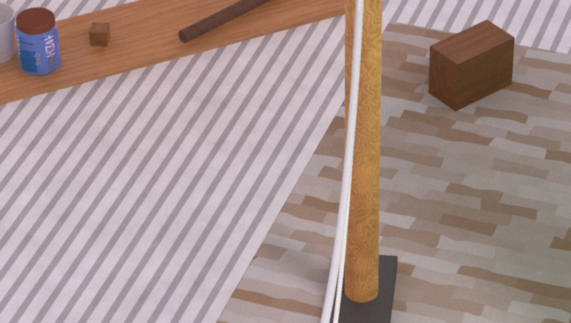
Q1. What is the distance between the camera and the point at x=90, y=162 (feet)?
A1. 11.3 feet

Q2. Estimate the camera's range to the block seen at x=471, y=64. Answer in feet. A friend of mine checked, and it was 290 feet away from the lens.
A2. About 6.4 feet, going by the photo. Is 290 feet a typo?

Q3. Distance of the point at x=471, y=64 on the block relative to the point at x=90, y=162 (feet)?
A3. 5.2 feet

